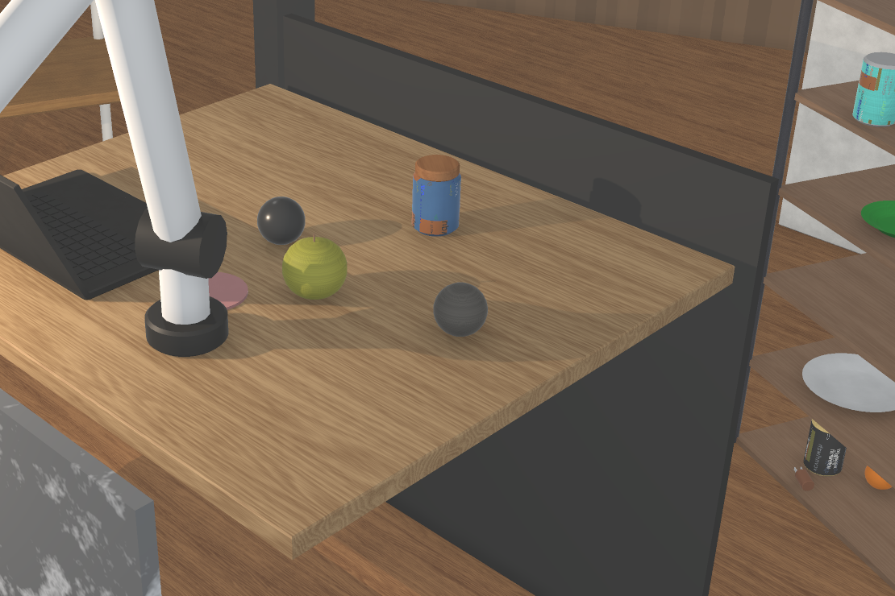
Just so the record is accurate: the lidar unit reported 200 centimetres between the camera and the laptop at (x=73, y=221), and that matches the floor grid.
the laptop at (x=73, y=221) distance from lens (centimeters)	200
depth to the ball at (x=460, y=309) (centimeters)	171
